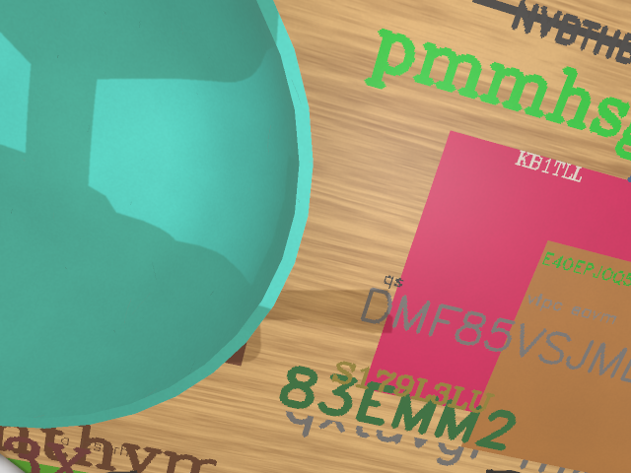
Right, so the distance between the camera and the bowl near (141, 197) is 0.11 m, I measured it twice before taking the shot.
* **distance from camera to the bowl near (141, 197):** 0.11 m
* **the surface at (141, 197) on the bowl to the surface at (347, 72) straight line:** 0.058 m
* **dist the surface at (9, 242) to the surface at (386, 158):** 0.095 m
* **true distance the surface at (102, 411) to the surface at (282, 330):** 0.048 m
